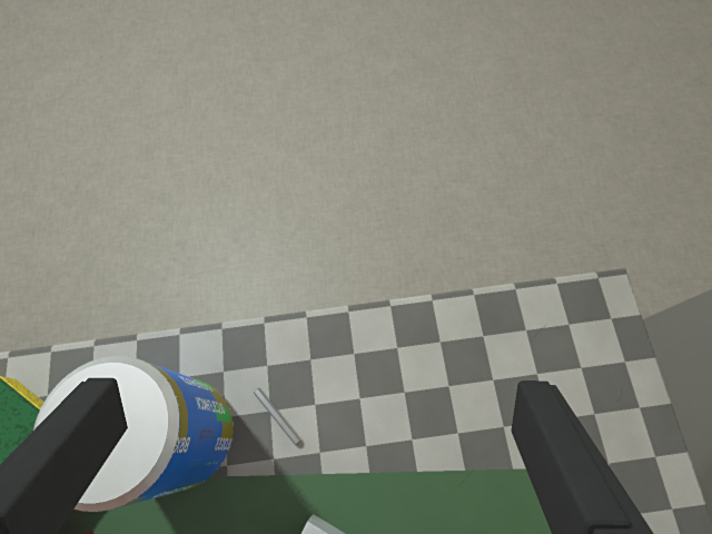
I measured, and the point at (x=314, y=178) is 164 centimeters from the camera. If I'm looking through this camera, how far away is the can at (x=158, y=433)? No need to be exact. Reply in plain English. 29 centimeters from the camera.
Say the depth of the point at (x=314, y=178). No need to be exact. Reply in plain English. Based on your figure, 164 centimeters.
